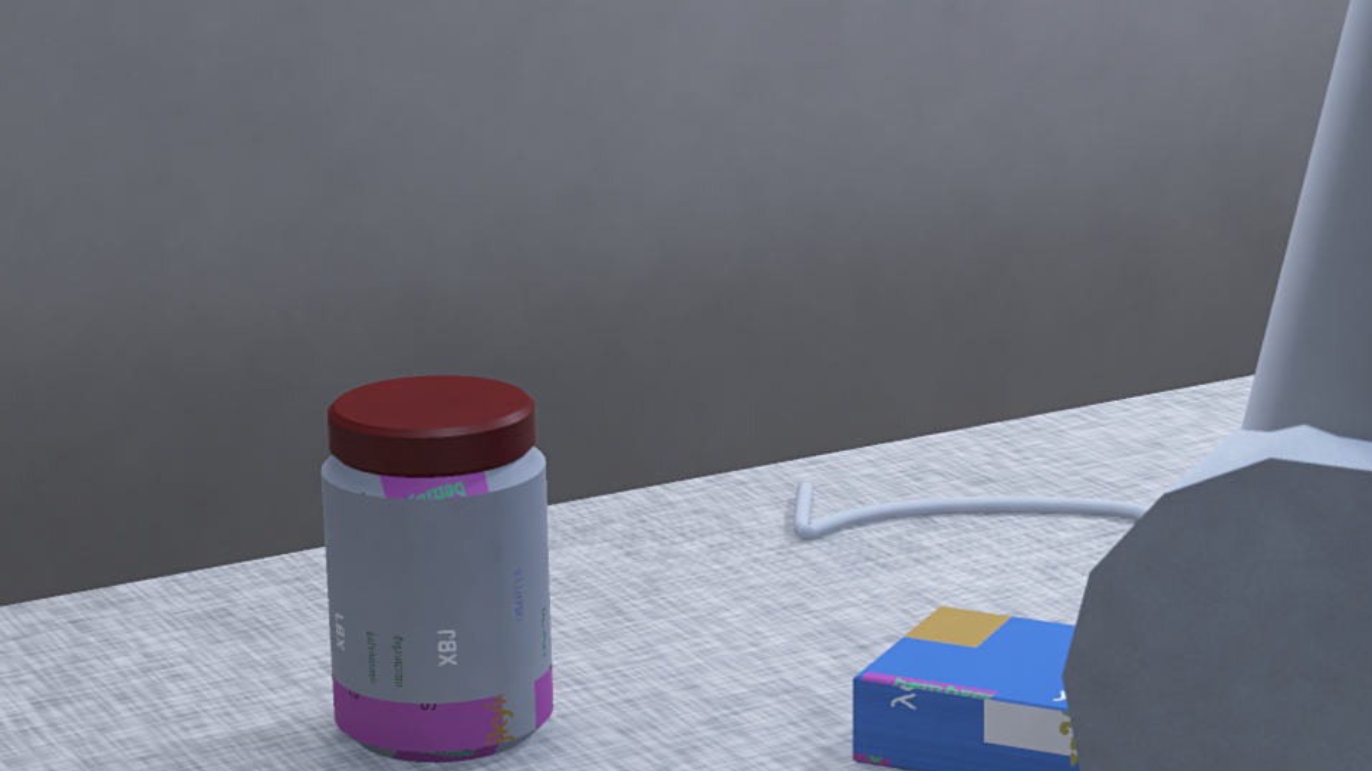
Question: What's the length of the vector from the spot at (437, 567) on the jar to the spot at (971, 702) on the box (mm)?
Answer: roughly 163 millimetres

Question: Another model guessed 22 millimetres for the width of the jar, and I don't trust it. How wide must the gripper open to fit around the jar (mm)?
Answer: 66 millimetres wide.

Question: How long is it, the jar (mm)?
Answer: That's around 117 millimetres.

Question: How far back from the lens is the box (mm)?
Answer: Somewhere near 954 millimetres.

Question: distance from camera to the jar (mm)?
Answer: About 950 millimetres from the camera.

